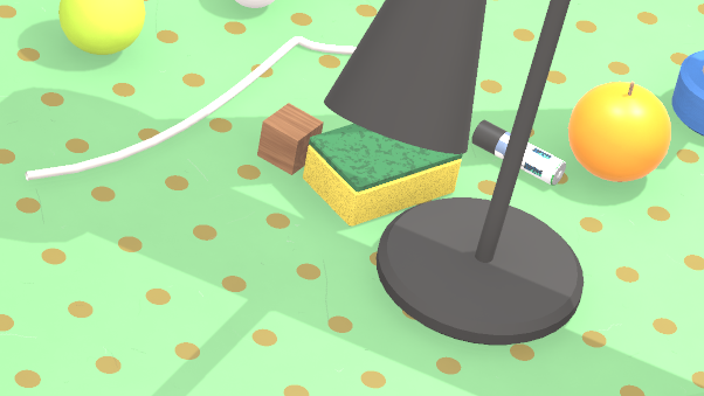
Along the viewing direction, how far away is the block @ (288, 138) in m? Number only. 1.87
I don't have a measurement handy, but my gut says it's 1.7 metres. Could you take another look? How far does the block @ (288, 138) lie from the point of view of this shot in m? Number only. 1.87
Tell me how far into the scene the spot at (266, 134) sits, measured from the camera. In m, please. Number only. 1.88
